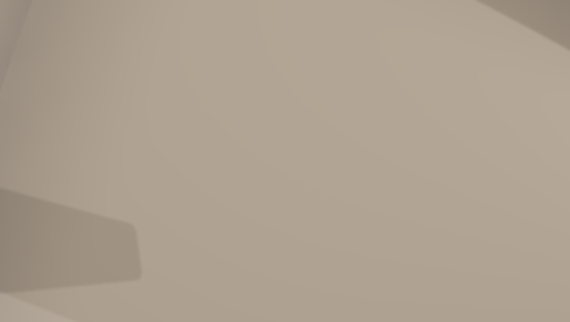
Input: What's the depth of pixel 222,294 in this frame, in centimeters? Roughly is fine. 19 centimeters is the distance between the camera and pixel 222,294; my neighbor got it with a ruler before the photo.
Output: 19 centimeters.
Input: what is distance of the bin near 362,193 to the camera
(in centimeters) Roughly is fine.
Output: ~19 centimeters.
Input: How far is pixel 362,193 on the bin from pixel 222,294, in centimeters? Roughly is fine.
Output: ~5 centimeters.
